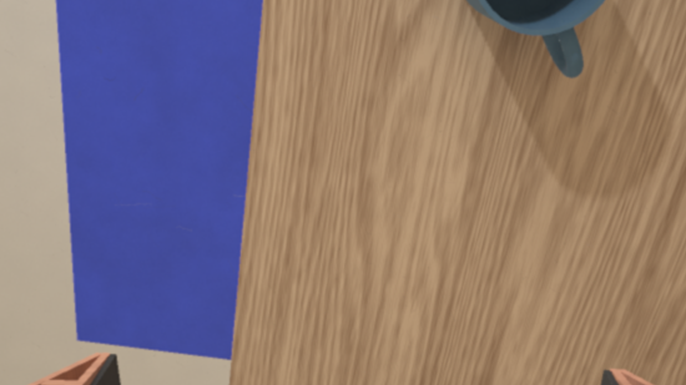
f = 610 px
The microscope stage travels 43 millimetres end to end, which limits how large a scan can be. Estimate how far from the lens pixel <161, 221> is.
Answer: 484 millimetres
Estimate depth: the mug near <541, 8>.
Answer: 407 millimetres
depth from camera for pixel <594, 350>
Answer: 506 millimetres
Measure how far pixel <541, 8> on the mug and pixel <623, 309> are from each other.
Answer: 252 millimetres
